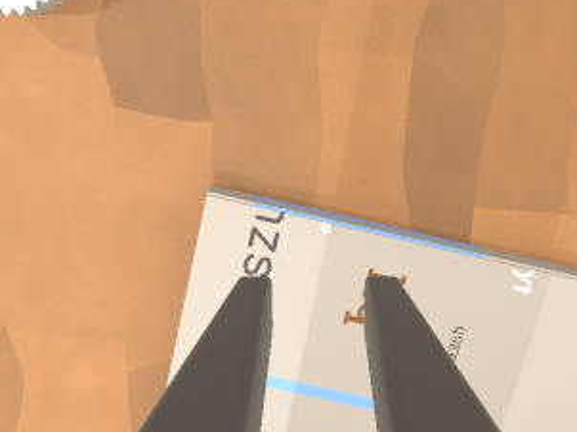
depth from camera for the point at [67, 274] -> Approx. 246 millimeters
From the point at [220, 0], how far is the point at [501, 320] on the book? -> Approx. 140 millimeters
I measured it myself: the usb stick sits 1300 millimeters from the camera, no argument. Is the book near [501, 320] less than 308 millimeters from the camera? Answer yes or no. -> Yes
